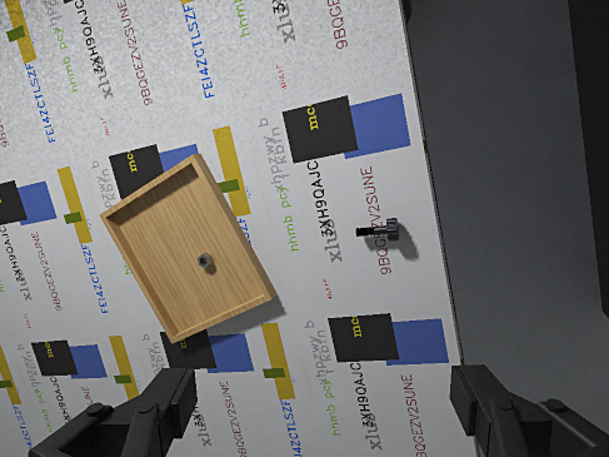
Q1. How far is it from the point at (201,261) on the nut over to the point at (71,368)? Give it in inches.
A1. 9.8

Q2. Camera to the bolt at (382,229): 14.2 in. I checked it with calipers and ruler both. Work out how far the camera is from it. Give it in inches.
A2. 14.2

